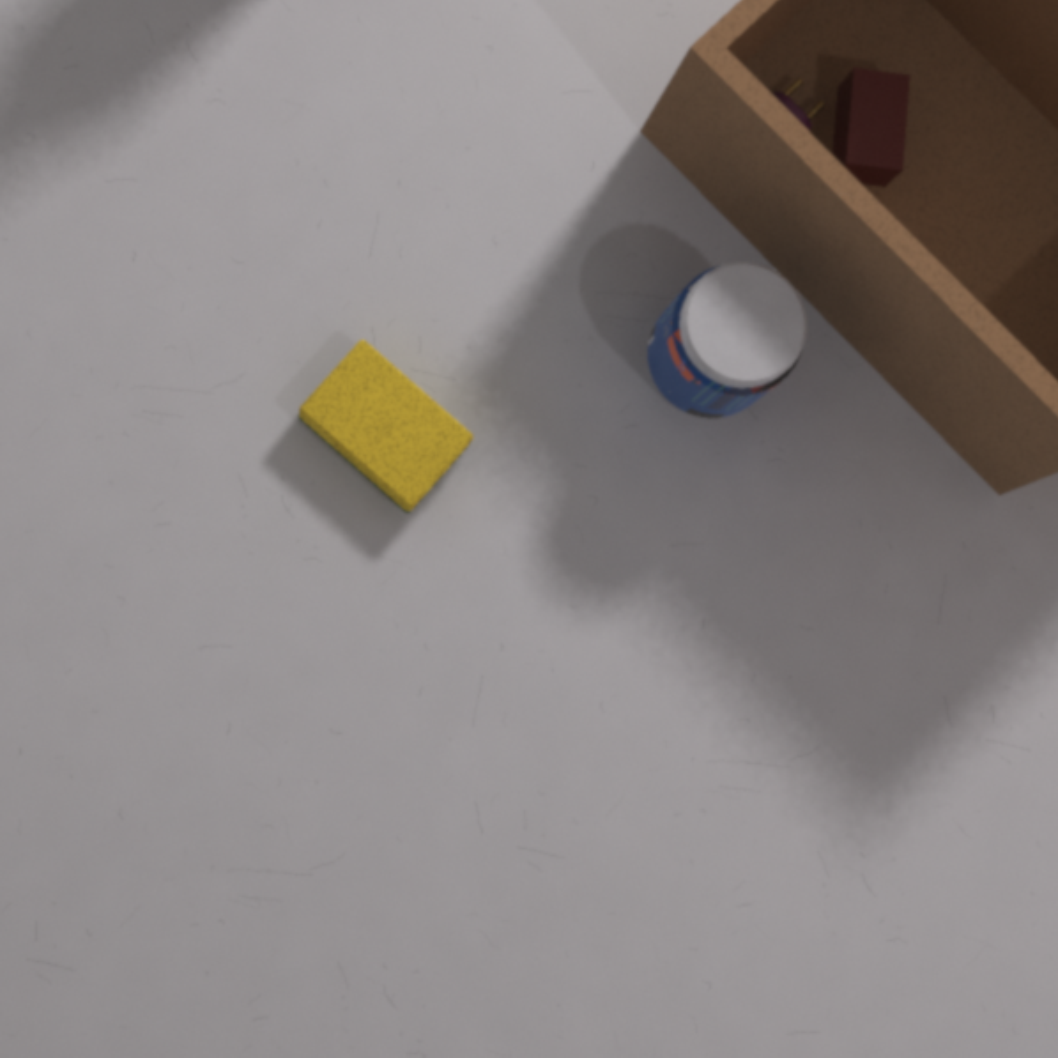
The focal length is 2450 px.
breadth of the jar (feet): 0.2
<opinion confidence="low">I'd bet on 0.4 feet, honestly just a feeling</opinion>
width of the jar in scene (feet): 0.2
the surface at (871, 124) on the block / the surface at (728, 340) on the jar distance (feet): 0.6
